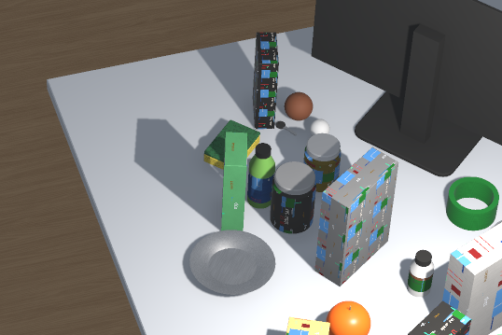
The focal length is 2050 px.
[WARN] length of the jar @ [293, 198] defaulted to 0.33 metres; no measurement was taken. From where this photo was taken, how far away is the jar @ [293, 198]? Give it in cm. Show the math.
Actual size ≈ 13.8 cm
Edge pixels: (290, 233), (295, 162)
Size in the image = √((295 - 290)² + (233 - 162)²) = 71 px
Depth = focal length × actual size / size in the image = 2050 × 13.8 / 71 = 398.5 cm
